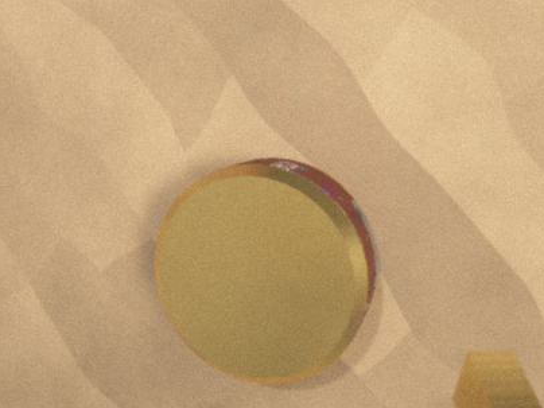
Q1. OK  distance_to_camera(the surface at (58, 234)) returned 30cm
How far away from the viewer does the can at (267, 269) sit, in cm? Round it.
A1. The depth is 23cm.

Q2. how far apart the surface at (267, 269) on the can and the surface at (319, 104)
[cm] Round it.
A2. Straight line: 7cm.

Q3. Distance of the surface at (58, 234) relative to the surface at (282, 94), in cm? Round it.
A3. It comes to 14cm.

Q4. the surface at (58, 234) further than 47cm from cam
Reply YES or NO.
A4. NO

